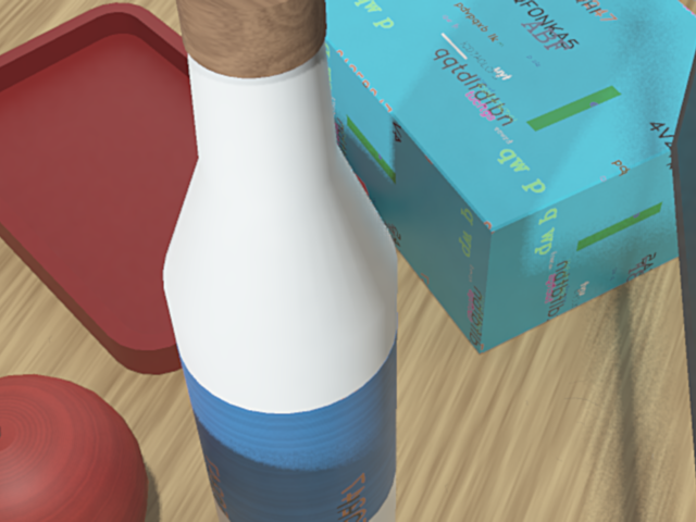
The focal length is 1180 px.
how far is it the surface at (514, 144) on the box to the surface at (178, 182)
160 mm
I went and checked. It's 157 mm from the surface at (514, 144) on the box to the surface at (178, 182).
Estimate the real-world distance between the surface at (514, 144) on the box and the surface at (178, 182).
157 mm
